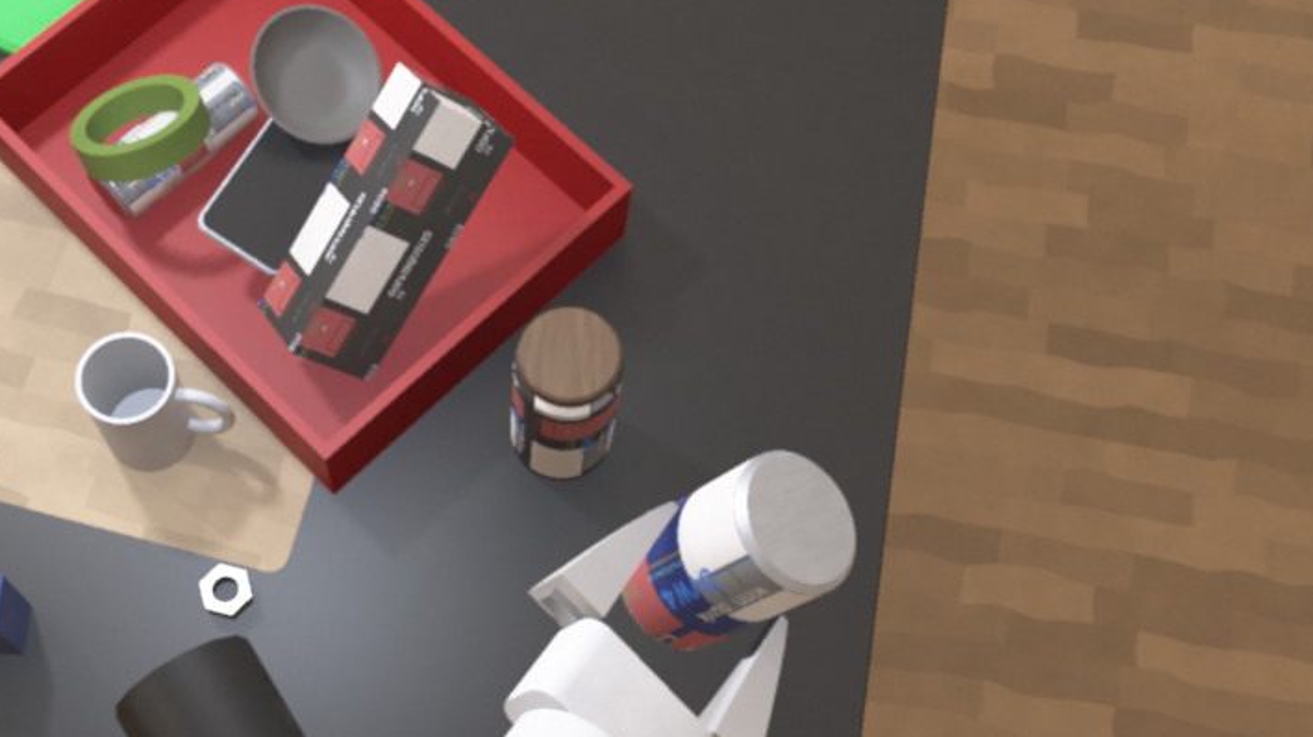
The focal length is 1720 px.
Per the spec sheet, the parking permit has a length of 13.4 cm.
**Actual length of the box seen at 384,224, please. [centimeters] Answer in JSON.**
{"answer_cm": 20.6}

